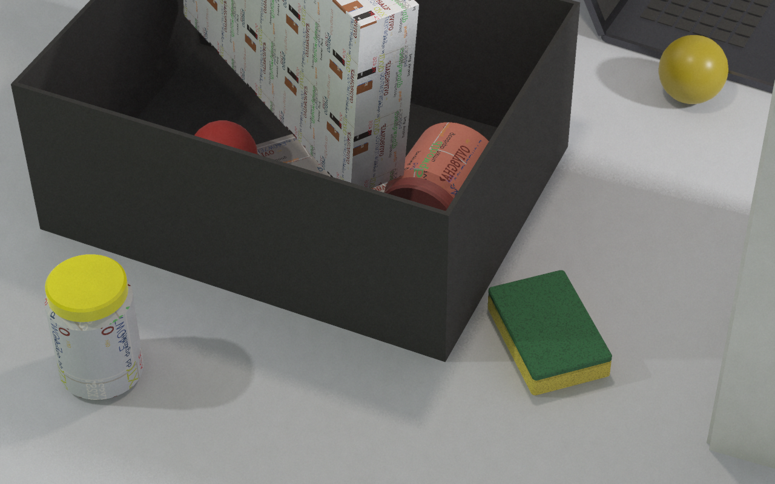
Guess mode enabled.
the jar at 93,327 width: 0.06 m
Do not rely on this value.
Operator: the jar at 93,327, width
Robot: 0.07 m.
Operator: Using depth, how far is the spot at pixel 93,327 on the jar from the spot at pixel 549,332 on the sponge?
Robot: 0.38 m.
